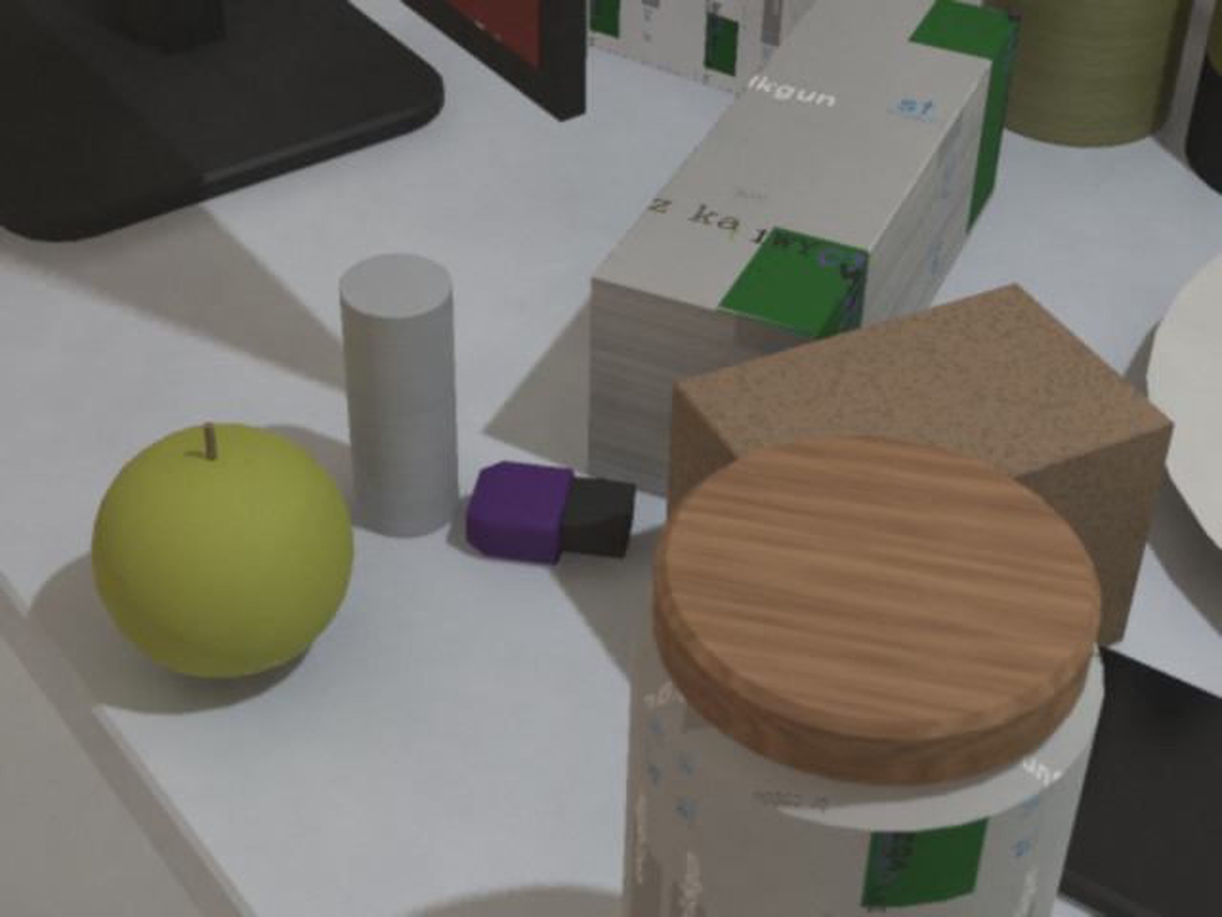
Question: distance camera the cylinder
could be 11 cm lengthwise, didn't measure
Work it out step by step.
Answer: Real span ~ 8.0 cm
Edge pixels: (395, 254), (404, 537)
Span in the image = sqrt((404 - 395)**2 + (537 - 254)**2) = 283 px
Focal length ~ 2140 px
Depth = focal length * real span / span in the image = 2140 * 8.0 / 283 = 60.5 cm
